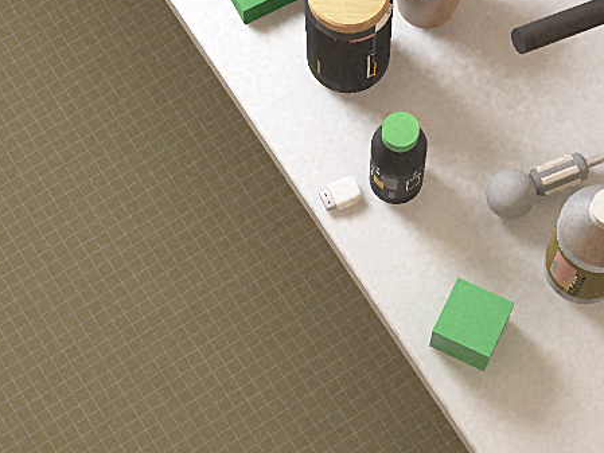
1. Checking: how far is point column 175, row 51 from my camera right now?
237 cm
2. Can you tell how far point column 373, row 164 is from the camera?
143 cm
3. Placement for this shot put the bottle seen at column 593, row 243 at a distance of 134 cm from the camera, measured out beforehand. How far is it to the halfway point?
67 cm
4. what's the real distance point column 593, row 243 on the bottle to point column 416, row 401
90 cm
